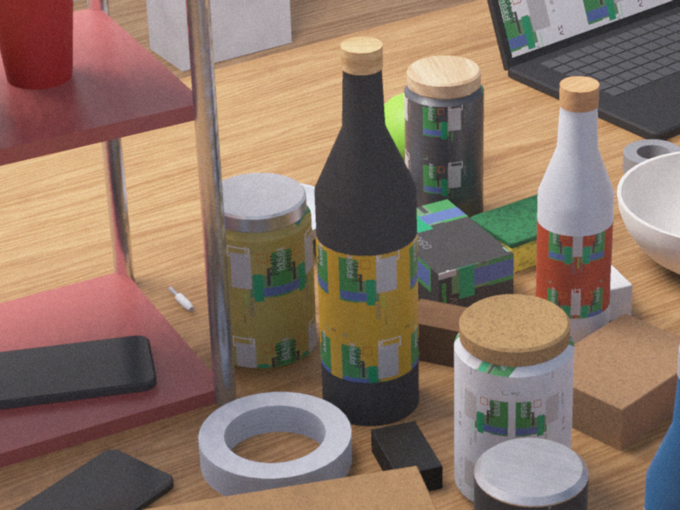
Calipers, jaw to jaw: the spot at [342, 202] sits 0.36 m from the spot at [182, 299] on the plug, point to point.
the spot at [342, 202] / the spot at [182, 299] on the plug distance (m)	0.36
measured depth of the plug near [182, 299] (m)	2.03
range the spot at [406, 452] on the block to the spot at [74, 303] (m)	0.45
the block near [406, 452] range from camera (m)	1.74
